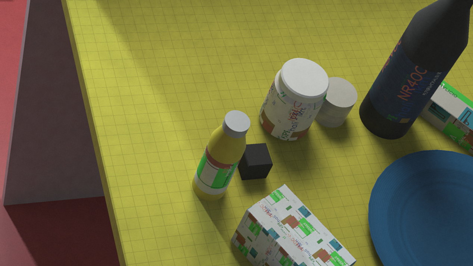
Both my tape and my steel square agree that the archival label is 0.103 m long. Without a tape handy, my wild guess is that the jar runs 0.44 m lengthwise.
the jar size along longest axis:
0.111 m
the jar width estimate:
0.069 m
